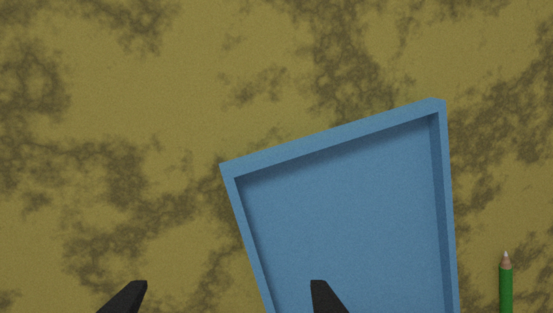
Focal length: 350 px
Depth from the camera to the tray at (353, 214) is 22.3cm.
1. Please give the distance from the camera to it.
22.3cm
